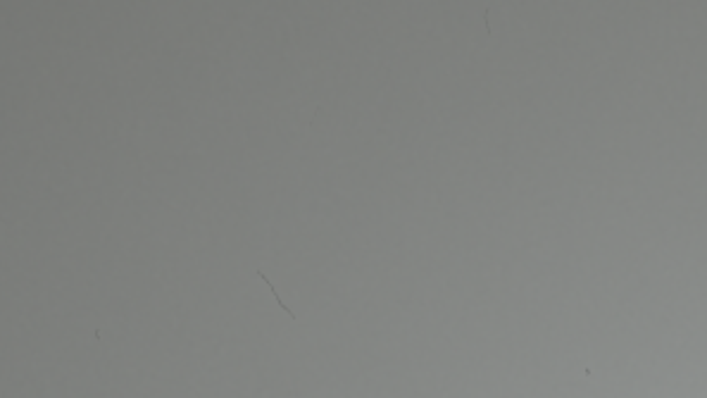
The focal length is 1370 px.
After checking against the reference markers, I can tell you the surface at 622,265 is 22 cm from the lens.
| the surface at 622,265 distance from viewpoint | 22 cm. |
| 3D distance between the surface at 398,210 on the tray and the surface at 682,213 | 4.5 cm. |
